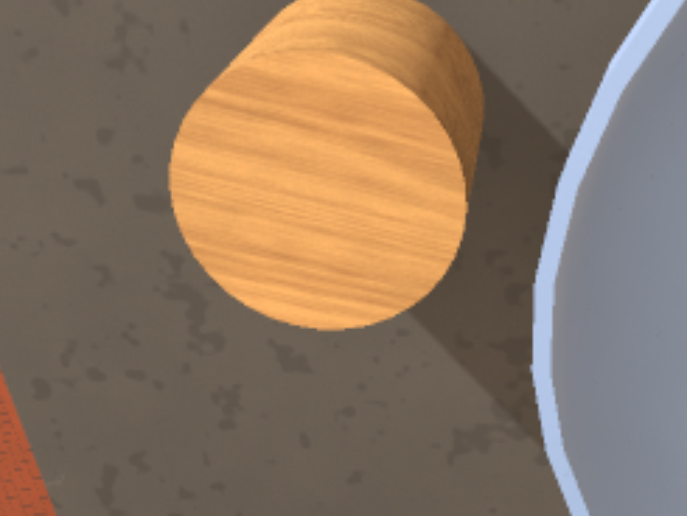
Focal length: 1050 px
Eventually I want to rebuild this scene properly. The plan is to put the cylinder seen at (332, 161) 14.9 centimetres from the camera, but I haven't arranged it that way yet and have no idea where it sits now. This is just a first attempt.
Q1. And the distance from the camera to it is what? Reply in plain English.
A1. Depth: 18.3 centimetres.

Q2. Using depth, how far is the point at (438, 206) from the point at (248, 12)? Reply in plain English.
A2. It comes to 7.1 centimetres.

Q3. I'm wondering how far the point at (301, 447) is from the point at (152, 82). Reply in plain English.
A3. Around 10.2 centimetres, point to point.

